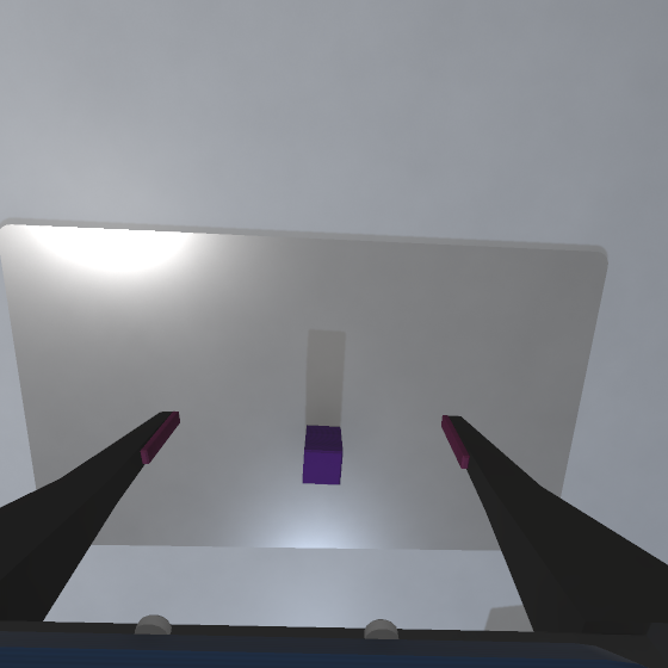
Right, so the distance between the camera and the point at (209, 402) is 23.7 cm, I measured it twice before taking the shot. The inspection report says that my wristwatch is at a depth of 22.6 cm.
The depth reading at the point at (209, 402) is 23.7 cm.
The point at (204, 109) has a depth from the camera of 20.1 cm.
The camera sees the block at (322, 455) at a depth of 21.1 cm.
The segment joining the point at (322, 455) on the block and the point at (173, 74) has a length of 23 cm.
